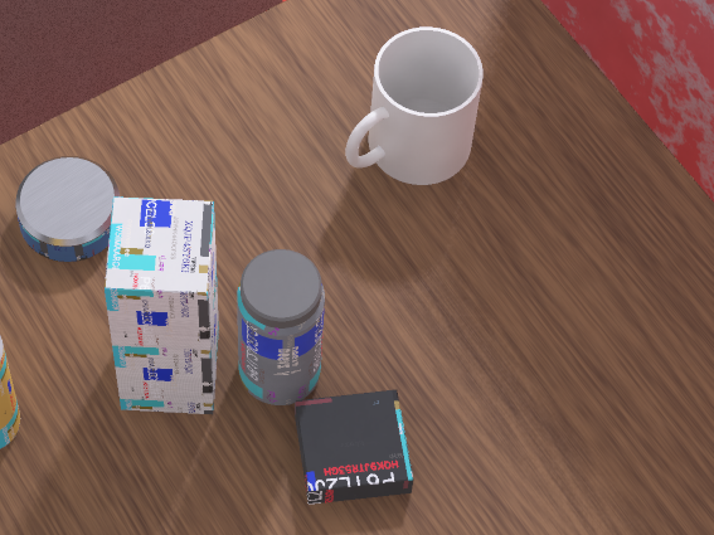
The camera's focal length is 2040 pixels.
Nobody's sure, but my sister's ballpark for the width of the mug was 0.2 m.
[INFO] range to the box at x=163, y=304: 1.43 m.
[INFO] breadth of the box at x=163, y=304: 0.08 m.
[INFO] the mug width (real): 0.09 m.
